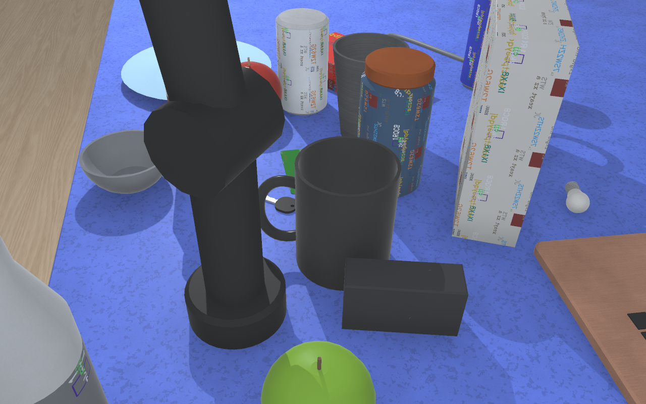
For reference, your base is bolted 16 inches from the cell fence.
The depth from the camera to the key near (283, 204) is 22.5 inches.
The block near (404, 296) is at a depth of 16.5 inches.
